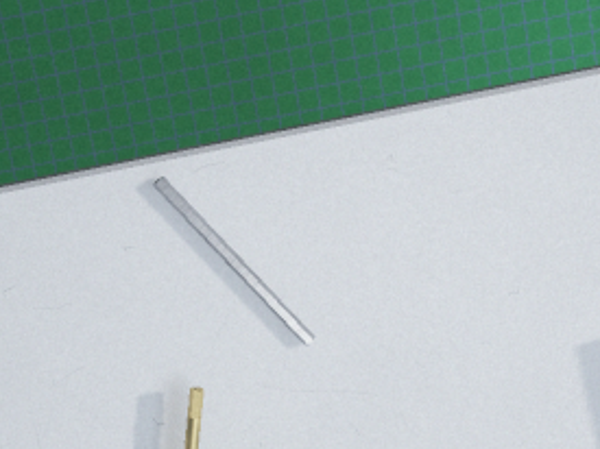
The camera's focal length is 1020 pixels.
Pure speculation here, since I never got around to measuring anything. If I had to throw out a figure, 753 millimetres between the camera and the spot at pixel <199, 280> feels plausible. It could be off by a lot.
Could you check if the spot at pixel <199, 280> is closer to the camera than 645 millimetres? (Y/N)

Y.

